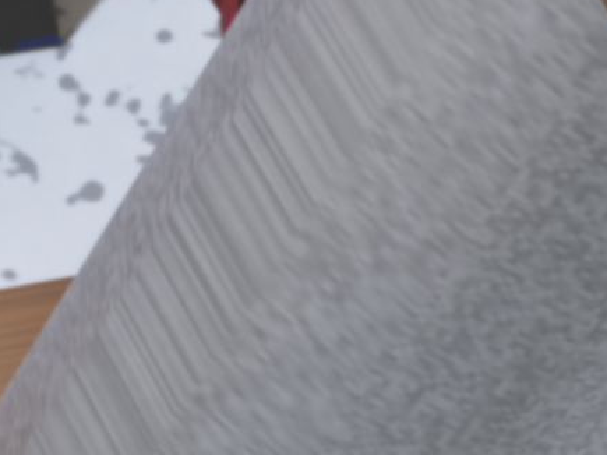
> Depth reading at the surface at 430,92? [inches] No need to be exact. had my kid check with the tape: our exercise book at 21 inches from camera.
16 inches
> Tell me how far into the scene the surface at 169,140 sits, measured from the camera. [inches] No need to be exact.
18 inches
